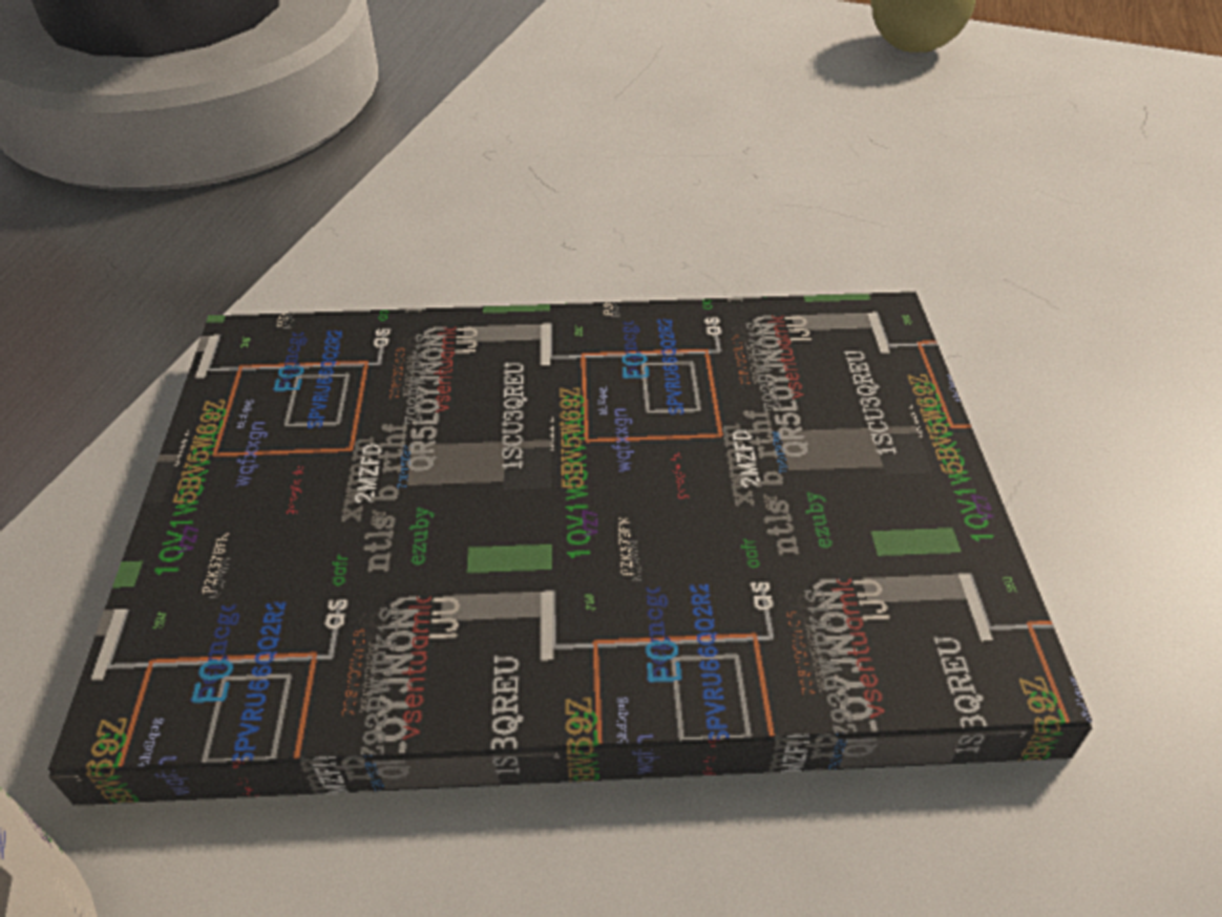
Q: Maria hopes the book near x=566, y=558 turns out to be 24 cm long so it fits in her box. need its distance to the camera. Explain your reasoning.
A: True span ≈ 19.5 cm
Edges: (120, 561), (1009, 519)
Span in the image = √((1009 − 120)² + (561 − 519)²) = 890 px
Focal length ≈ 1020 px
Depth = focal length × true span / span in the image = 1020 × 19.5 / 890 = 22.3 cm
